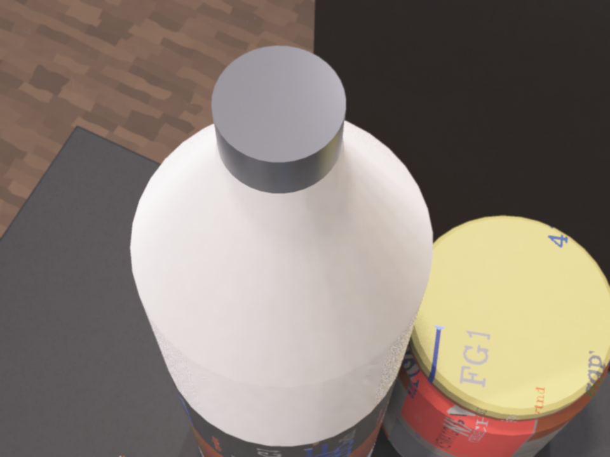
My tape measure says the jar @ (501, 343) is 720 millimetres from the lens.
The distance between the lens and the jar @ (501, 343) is 720 millimetres.
